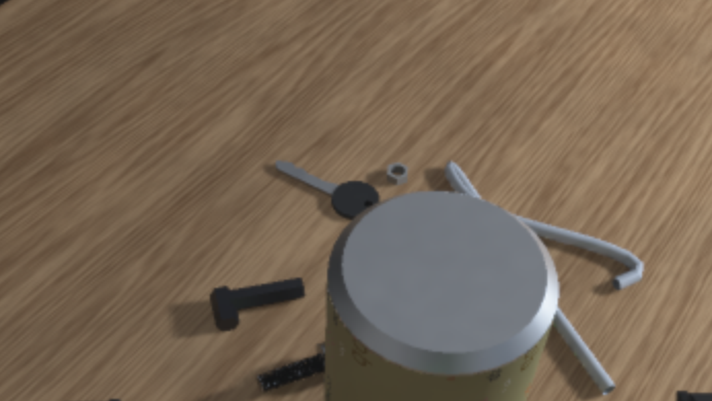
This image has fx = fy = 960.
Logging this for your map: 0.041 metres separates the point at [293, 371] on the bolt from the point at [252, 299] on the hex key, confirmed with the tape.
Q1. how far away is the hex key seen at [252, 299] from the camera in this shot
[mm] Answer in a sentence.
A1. That's 399 mm.

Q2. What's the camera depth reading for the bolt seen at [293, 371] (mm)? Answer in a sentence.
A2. The camera is 373 mm from the bolt seen at [293, 371].

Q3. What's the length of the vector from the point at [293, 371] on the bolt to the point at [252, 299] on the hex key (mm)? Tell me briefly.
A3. 41 mm, as you mentioned.

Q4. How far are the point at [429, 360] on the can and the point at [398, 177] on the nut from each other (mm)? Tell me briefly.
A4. 210 mm

